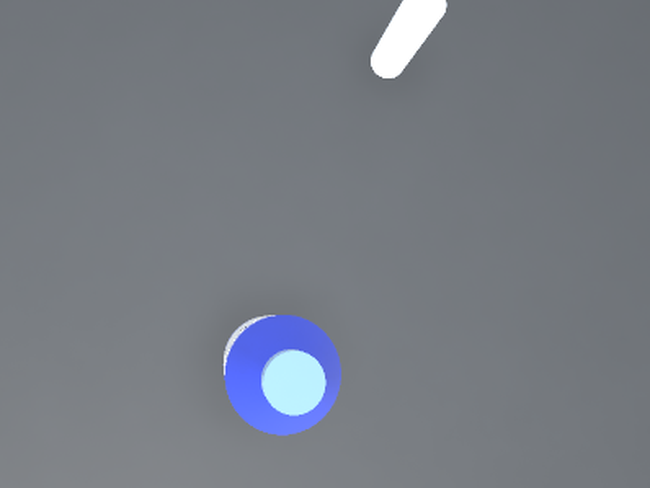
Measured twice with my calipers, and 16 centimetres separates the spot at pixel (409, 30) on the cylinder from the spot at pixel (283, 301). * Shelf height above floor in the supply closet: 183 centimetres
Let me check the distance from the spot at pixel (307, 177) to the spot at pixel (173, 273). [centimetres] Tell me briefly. 9.5 centimetres
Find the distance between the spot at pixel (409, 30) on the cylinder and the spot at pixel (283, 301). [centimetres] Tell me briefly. 16 centimetres, as you mentioned.
